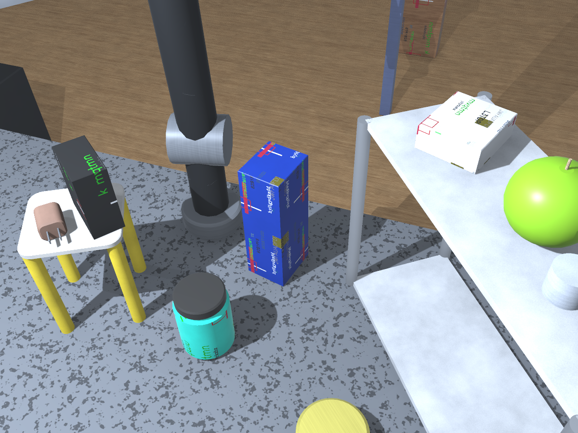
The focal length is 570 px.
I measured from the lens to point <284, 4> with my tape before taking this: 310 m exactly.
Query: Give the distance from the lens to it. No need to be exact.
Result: It looks closer to 306 centimetres, so I'd double-check that 310 m.
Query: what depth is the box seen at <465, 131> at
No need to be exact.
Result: The depth is 57 centimetres.
